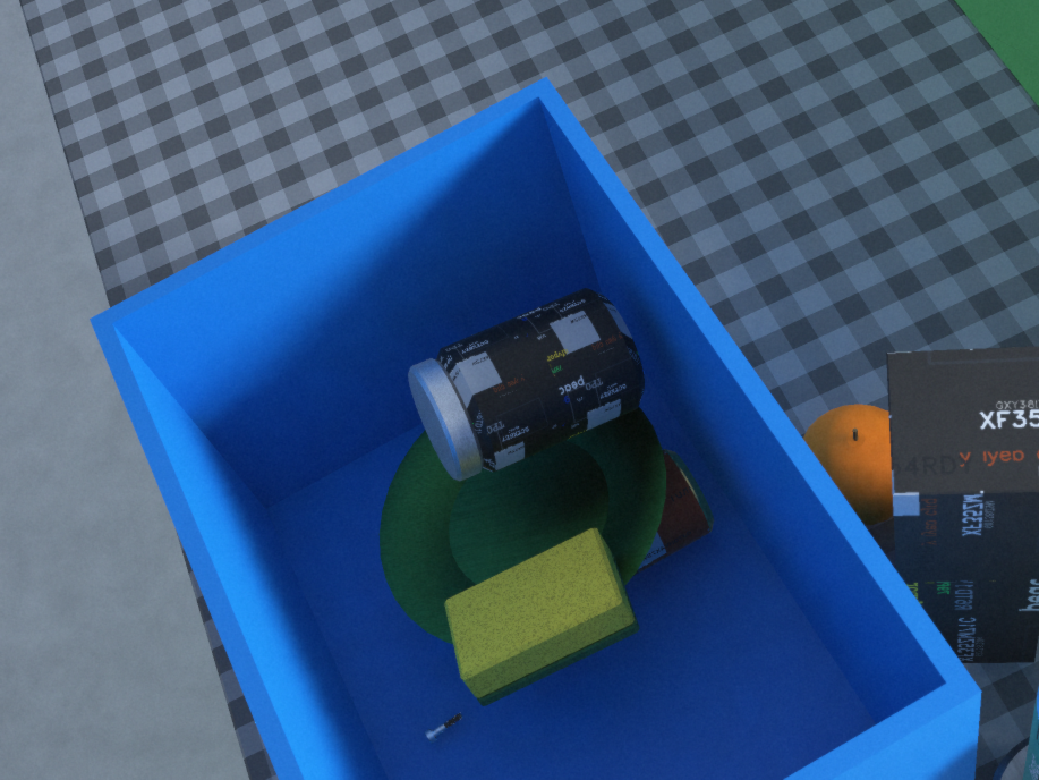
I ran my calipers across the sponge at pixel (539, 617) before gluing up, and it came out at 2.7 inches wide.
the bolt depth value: 40.3 inches
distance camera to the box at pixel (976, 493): 31 inches
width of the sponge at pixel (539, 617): 2.7 inches
